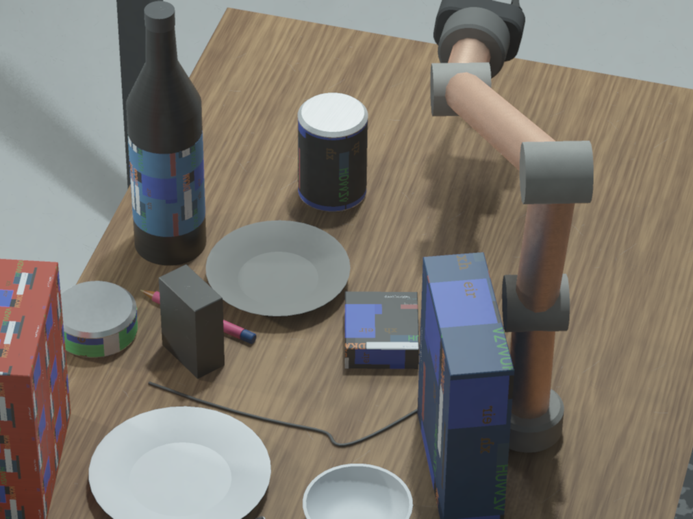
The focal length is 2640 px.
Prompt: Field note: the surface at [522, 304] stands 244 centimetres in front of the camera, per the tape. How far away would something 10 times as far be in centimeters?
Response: 2440

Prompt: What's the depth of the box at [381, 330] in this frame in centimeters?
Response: 264

